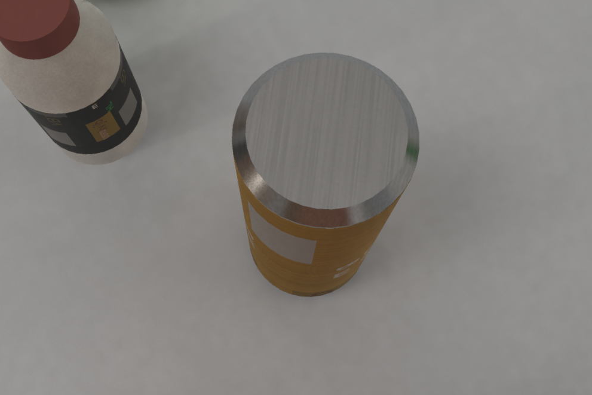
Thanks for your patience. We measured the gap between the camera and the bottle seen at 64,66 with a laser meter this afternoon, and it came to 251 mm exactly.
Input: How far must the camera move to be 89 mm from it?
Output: 162 mm.
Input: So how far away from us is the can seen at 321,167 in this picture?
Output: About 189 mm.
